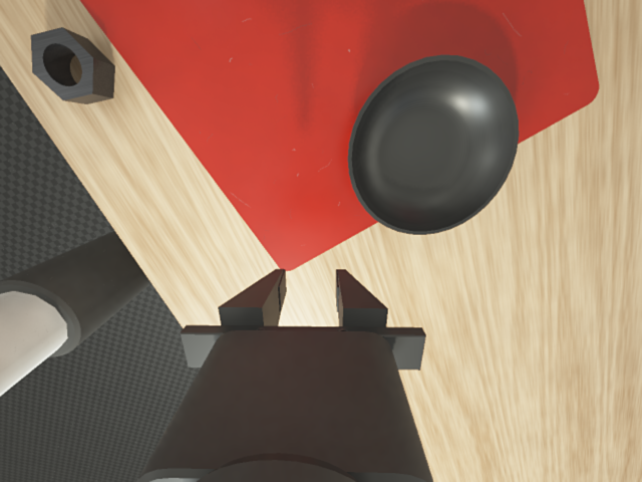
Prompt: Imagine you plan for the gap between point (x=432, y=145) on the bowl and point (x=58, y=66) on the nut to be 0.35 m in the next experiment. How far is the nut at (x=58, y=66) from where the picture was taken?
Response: about 0.183 m

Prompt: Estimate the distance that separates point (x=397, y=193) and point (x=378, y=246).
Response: about 0.053 m

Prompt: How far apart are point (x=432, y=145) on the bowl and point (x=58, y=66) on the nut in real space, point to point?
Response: about 0.281 m

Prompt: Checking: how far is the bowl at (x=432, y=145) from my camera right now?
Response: about 0.208 m

